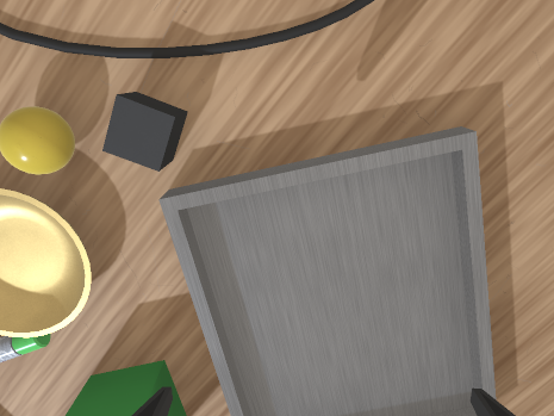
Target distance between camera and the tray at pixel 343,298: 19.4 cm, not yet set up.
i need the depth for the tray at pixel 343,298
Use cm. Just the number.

23

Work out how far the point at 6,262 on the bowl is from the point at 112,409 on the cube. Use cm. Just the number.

9.3

